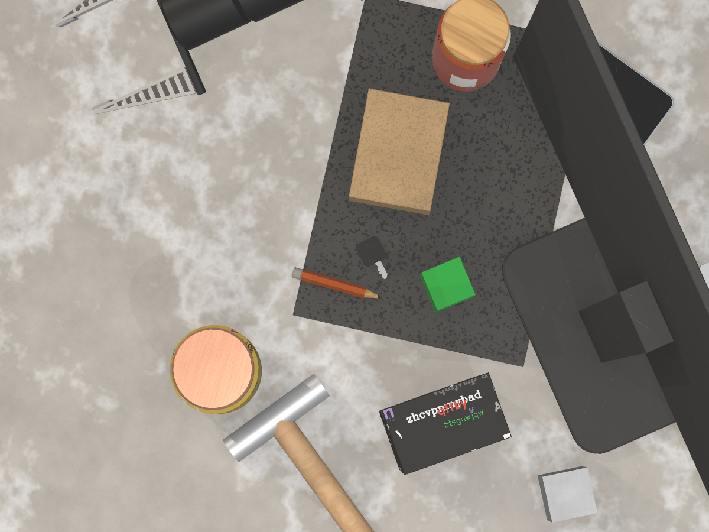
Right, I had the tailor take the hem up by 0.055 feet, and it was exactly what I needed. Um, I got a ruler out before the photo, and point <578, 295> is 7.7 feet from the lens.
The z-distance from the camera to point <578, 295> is 7.7 feet.
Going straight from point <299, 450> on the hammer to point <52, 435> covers 1.1 feet.
